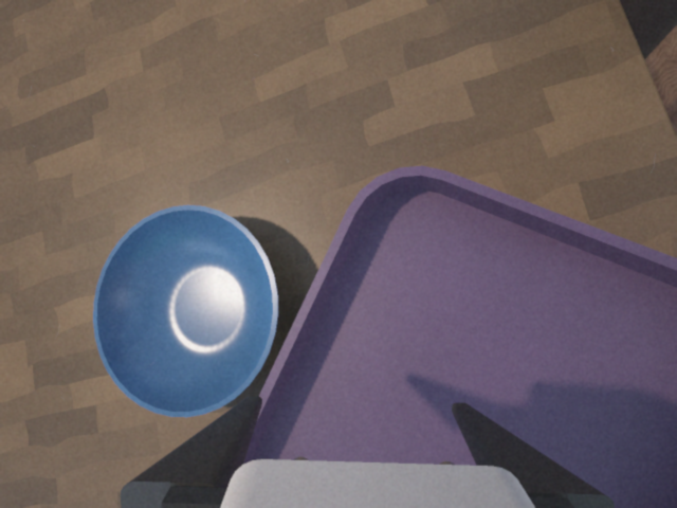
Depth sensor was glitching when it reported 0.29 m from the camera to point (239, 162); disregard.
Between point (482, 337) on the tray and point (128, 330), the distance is 0.226 m.
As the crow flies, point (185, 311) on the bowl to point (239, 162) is 0.111 m.
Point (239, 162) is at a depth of 0.267 m.
